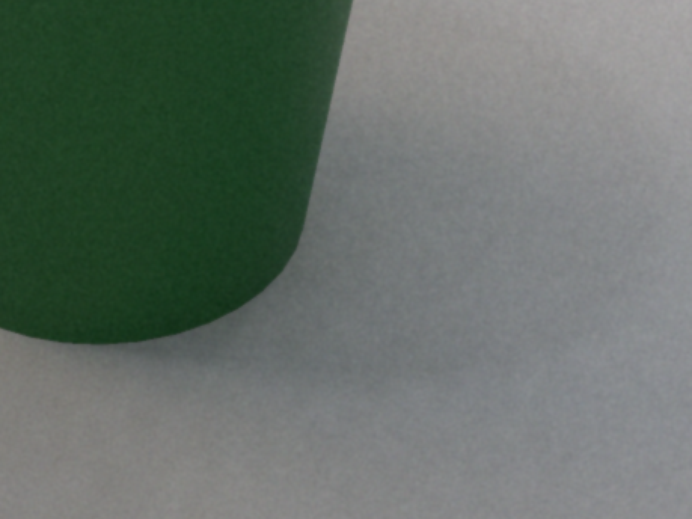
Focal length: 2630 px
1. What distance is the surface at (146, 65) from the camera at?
29.8 cm.
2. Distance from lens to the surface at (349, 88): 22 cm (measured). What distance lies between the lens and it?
22 cm.
